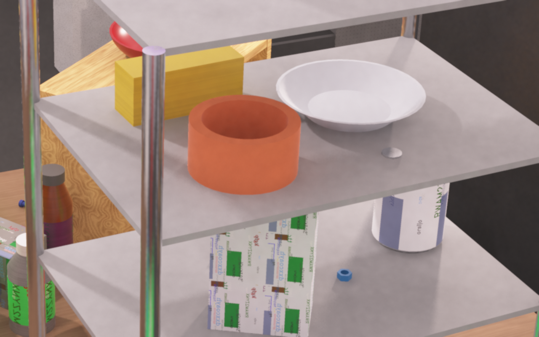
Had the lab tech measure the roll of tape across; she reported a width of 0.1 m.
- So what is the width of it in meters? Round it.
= 0.1
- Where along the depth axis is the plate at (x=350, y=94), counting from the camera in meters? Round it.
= 1.6
